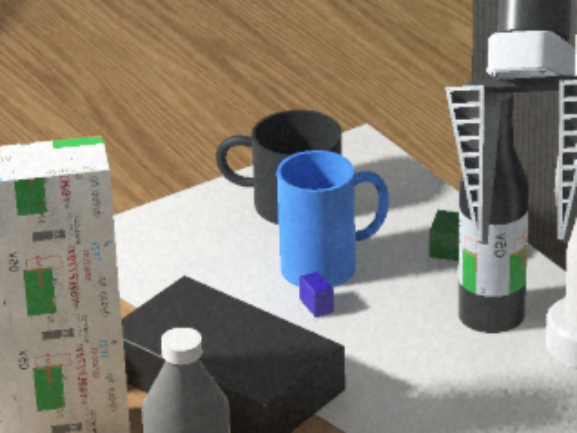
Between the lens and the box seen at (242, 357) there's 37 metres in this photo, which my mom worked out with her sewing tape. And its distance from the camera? About 2.3 metres, going by the photo. Is 37 metres a typo?
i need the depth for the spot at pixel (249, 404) roughly 2.2 metres
